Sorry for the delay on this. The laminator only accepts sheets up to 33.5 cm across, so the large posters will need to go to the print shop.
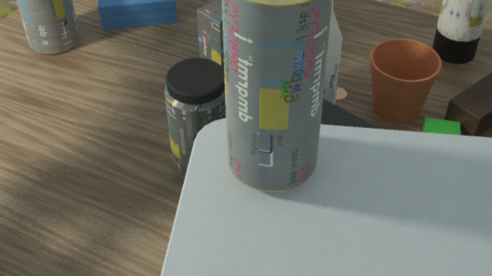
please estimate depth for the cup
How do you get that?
Real span ≈ 7.4 cm
Endpoints: (372, 81), (434, 81)
Span in the image = 434 - 372 = 62 px
Focal length ≈ 640 px
Distance from the camera = focal length × real span / span in the image = 640 × 7.4 / 62 = 76.4 cm
